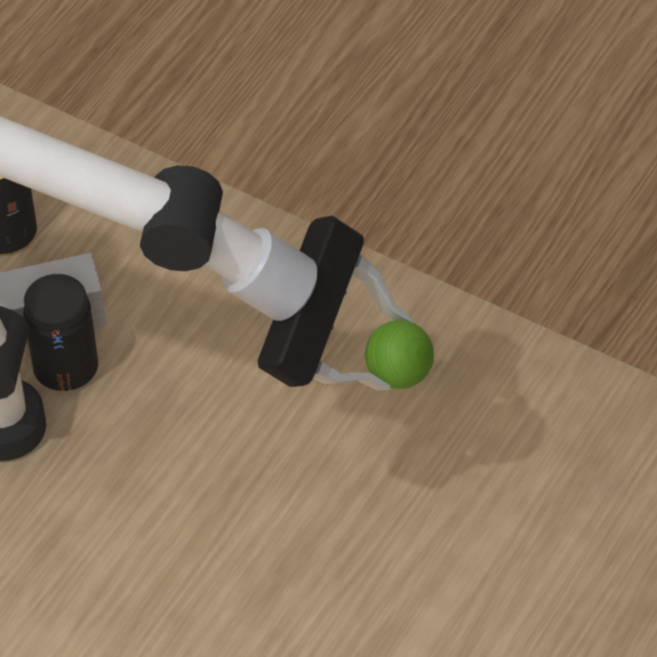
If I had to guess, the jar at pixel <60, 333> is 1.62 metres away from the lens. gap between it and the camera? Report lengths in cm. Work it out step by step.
Physical span ≈ 6.3 cm
Edges: (28, 337), (93, 326)
Span in the image = √((93 − 28)² + (337 − 326)²) = 66 px
Focal length ≈ 2390 px
Distance = focal length × physical span / span in the image = 2390 × 6.3 / 66 = 228.1 cm
